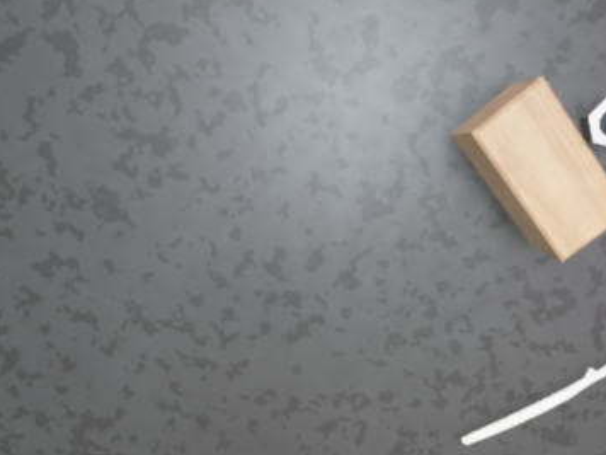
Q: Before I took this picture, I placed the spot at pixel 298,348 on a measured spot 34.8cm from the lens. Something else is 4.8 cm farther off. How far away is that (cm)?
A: 39.6 cm
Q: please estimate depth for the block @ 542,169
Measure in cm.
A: 26.4 cm
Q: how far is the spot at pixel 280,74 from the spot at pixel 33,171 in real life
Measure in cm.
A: 16.2 cm
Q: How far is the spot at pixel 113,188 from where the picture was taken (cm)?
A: 34 cm
